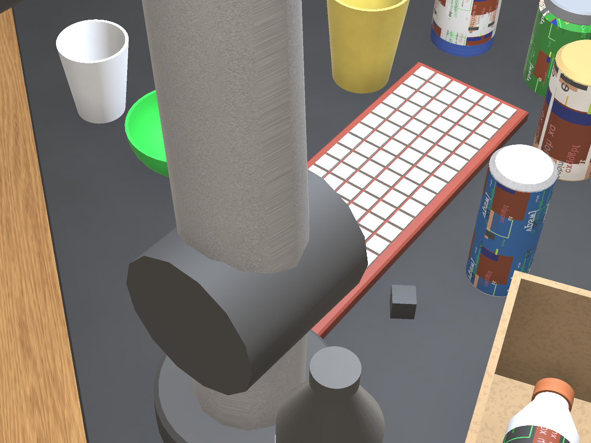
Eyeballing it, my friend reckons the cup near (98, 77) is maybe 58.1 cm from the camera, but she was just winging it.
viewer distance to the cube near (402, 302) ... 86.9 cm
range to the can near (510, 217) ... 82.8 cm
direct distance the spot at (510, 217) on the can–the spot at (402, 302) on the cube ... 11.4 cm
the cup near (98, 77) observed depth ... 99 cm
